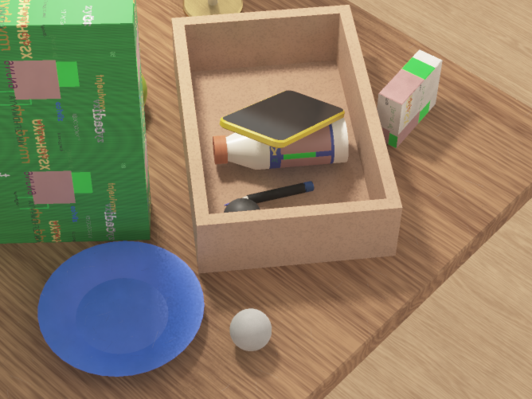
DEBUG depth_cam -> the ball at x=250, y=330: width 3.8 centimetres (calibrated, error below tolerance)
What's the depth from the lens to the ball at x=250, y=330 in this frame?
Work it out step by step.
Real span = 3.8 cm (given)
Edge pixels: (230, 330), (271, 330)
Span in pixels = 271 - 230 = 41 px
Focal length: about 1300 px
Depth = focal length * real span / span in pixels = 1300 * 3.8 / 41 = 120.5 cm
